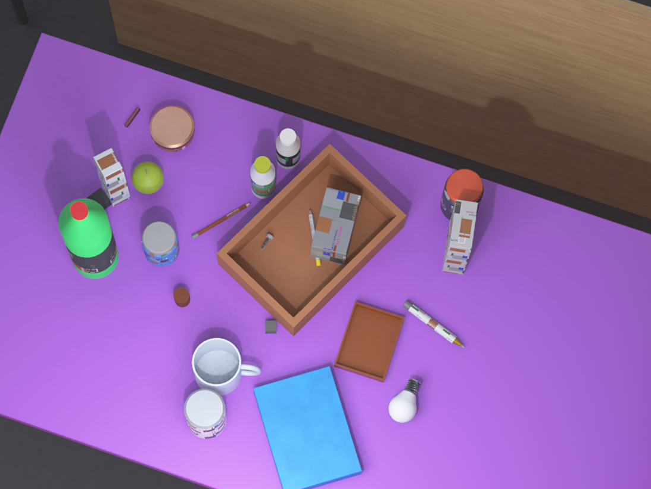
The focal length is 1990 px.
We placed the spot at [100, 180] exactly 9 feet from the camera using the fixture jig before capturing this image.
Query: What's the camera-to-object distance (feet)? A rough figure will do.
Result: 9 feet
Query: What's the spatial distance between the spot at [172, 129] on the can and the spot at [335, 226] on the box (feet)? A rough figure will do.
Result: 1 foot
